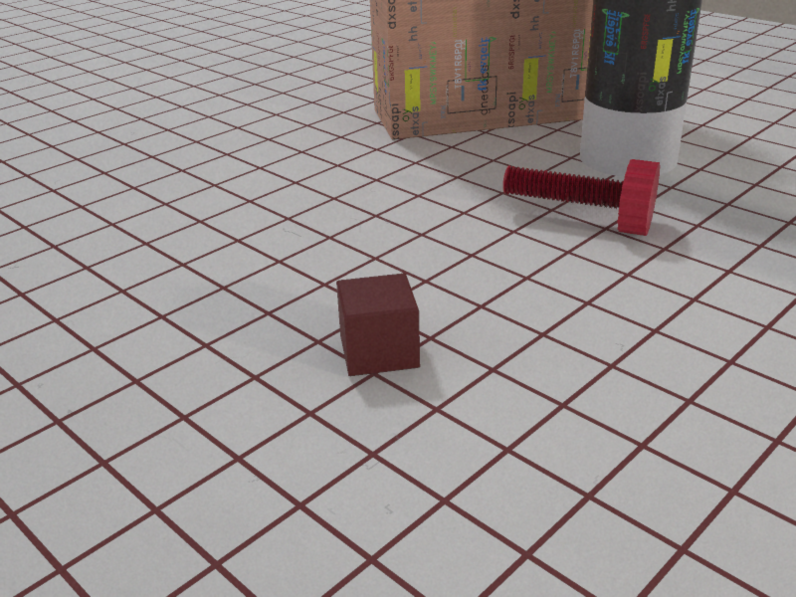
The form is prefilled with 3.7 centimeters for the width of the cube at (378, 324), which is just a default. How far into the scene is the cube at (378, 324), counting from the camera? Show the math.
Physical size ≈ 3.1 cm
Edges: (340, 328), (417, 320)
Size in pixels = sqrt((417 - 340)^2 + (328 - 320)^2) = 77 px
Focal length ≈ 860 px
Depth = focal length * physical size / size in pixels = 860 * 3.1 / 77 = 34.6 cm
